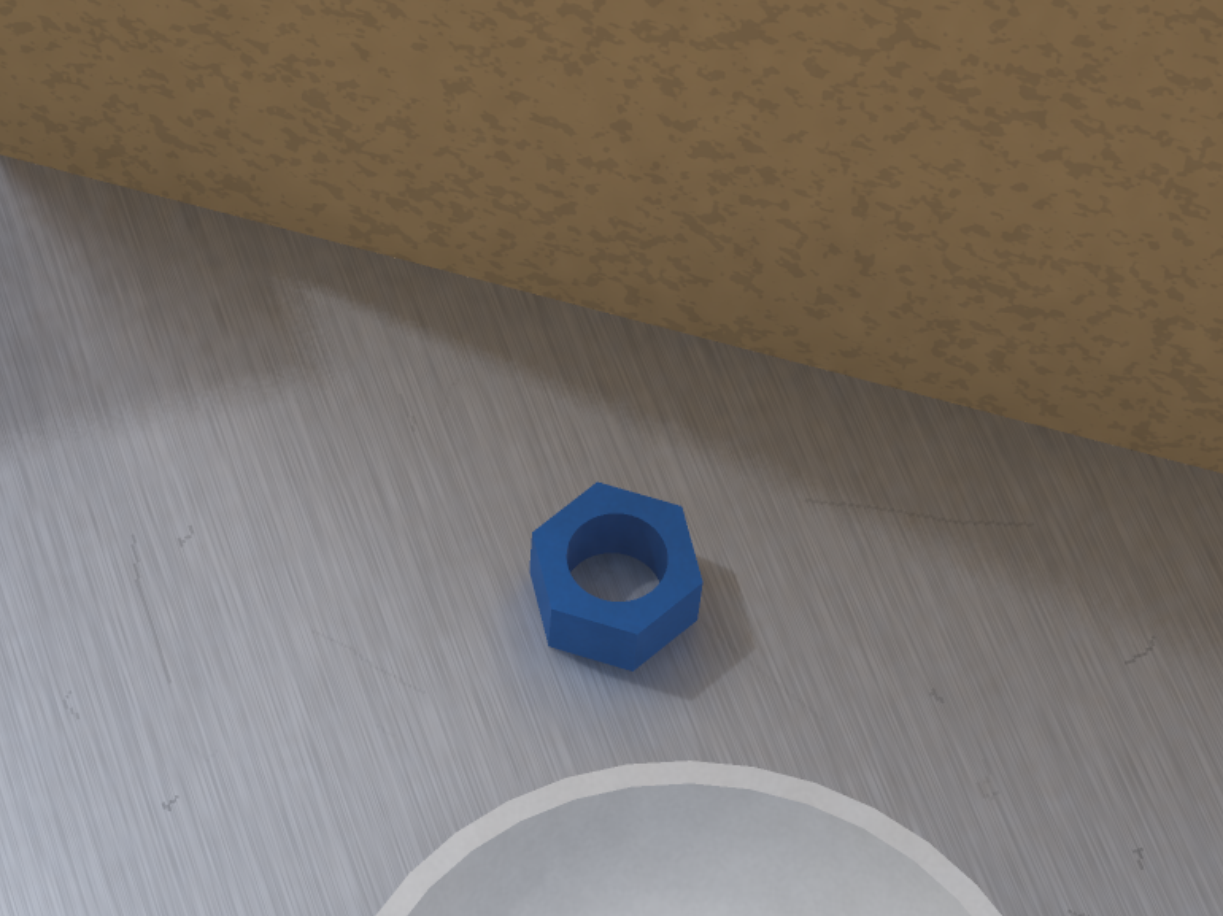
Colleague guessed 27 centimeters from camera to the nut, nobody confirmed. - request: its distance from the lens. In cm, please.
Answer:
52.6
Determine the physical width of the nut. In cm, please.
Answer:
2.2
